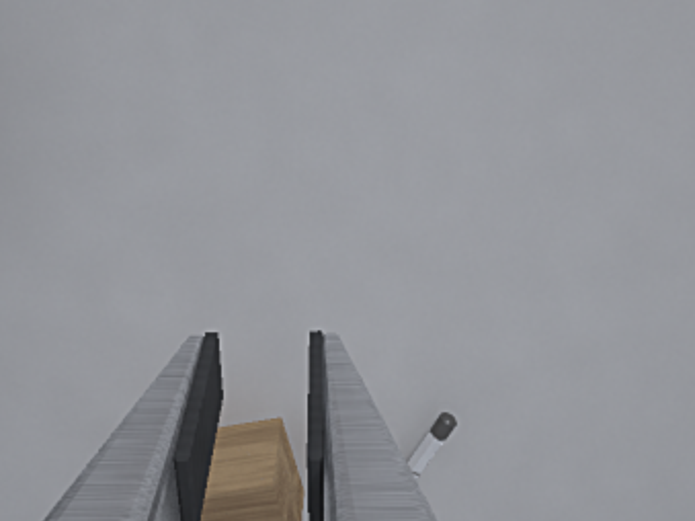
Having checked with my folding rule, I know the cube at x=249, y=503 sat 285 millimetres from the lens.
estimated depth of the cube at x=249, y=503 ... 285 millimetres.
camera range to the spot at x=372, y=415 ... 108 millimetres.
